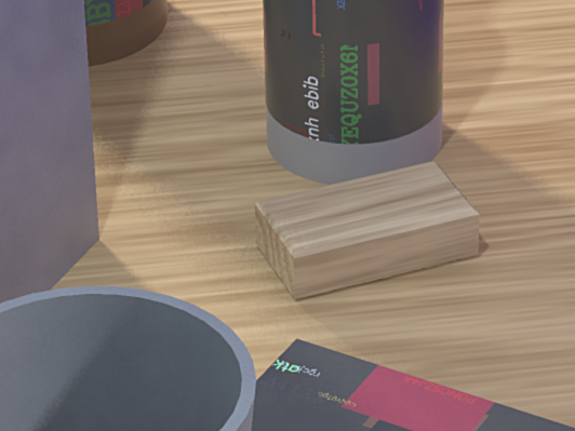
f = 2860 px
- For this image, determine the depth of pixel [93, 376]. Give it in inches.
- 25.3 in
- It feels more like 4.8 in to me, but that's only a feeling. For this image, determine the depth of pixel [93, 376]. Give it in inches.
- 25.3 in
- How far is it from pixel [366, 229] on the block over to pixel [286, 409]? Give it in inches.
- 4 in
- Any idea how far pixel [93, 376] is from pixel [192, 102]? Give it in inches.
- 10.7 in
